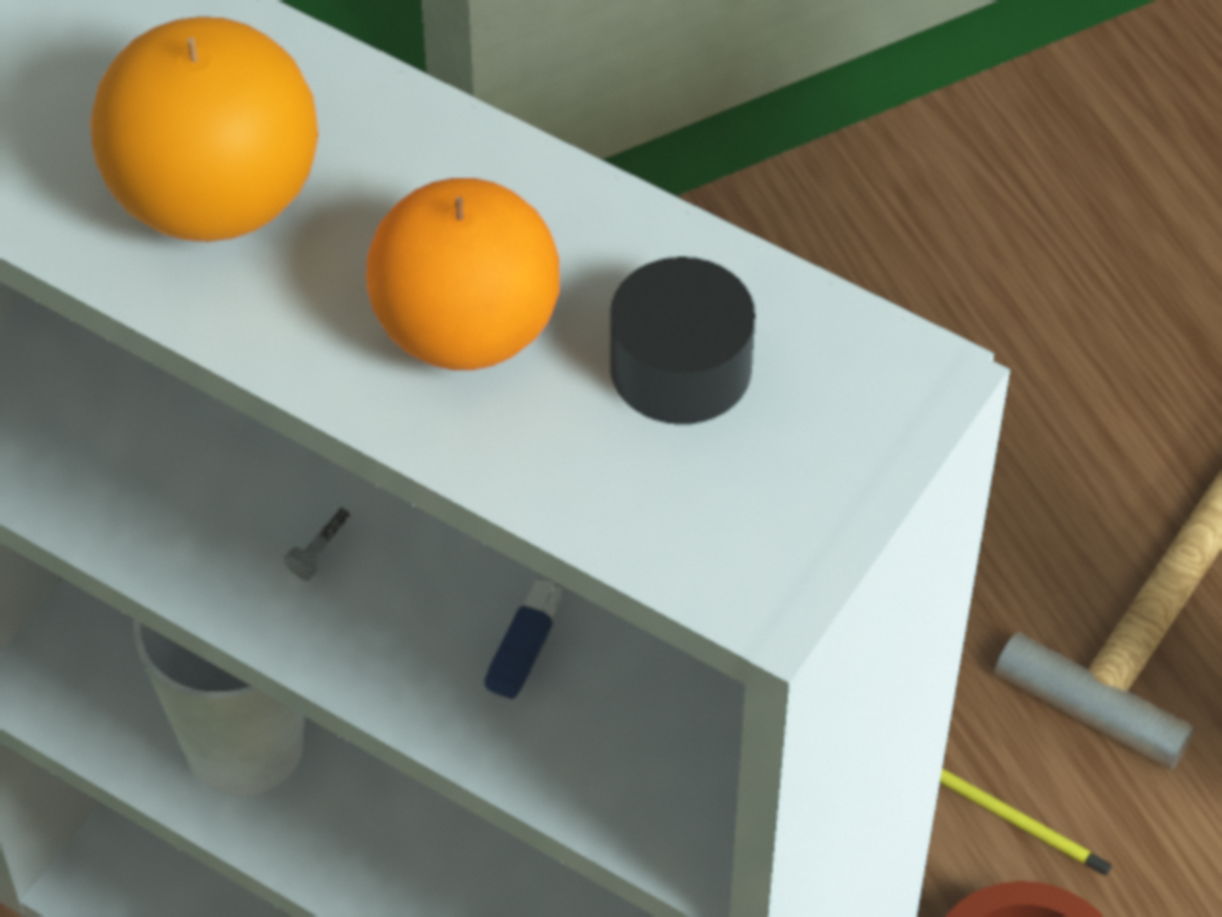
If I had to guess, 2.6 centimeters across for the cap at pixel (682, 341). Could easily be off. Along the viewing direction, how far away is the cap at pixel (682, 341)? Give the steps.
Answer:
True span: about 4.9 cm
Edge pixels: (610, 341), (753, 341)
Span in the image = 753 - 610 = 143 px
Focal length: about 3310 px
Distance = focal length * true span / span in the image = 3310 * 4.9 / 143 = 113.4 cm
